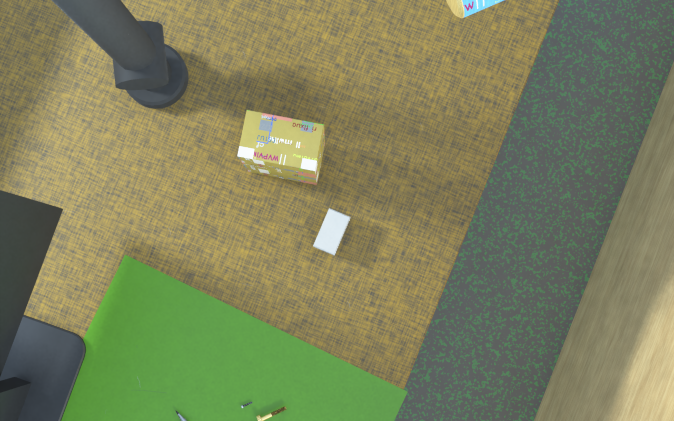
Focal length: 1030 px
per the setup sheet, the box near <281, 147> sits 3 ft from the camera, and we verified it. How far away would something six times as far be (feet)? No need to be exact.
18
